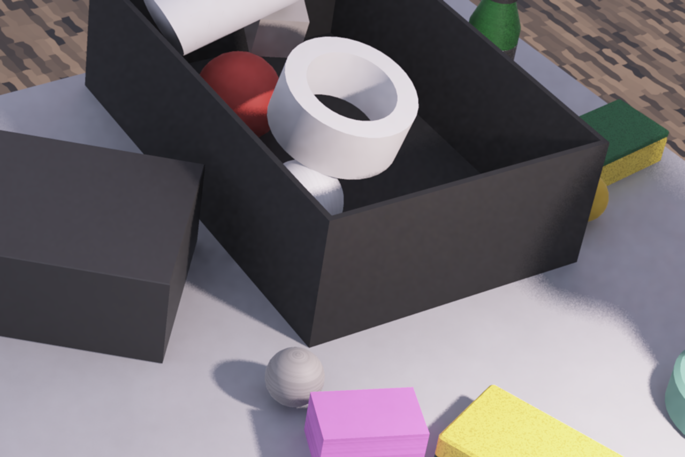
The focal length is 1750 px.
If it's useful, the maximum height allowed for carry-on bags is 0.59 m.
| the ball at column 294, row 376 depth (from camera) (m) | 1.23 |
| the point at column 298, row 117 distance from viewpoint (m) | 1.35 |
